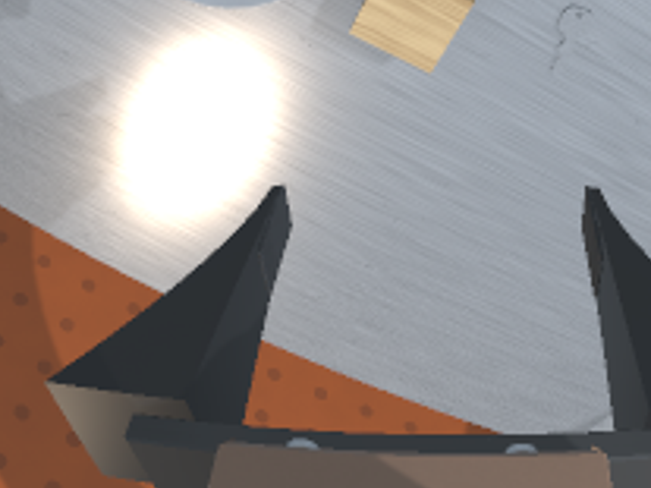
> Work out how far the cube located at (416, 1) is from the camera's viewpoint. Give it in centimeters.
Roughly 35.9 centimeters from the viewpoint.
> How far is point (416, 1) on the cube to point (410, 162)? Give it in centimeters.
My estimate is 15.5 centimeters.
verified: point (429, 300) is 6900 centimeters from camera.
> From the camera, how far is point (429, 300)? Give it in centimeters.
Roughly 59.4 centimeters. The 6900 centimeters figure must have the wrong number or unit.
